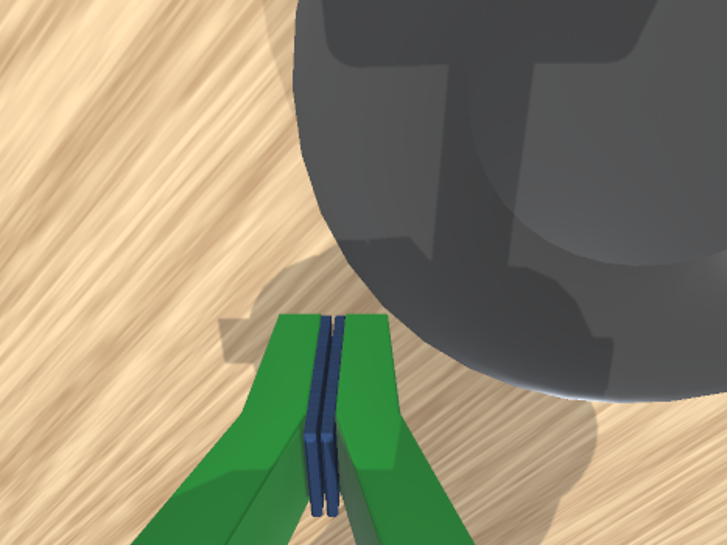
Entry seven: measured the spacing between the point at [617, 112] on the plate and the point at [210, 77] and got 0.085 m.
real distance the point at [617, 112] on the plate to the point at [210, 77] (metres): 0.085
